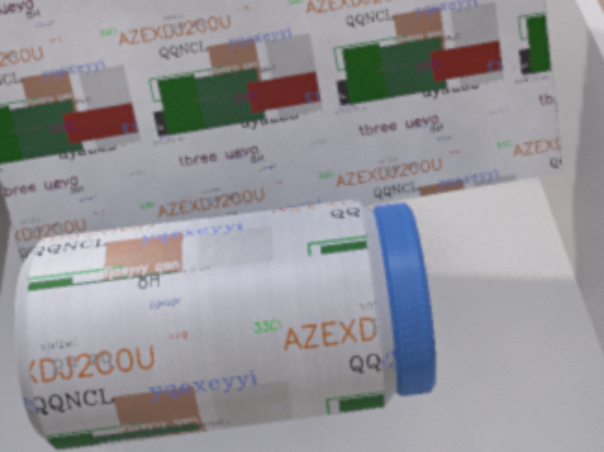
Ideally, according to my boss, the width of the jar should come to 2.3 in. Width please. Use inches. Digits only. 3
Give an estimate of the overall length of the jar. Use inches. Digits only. 5.7
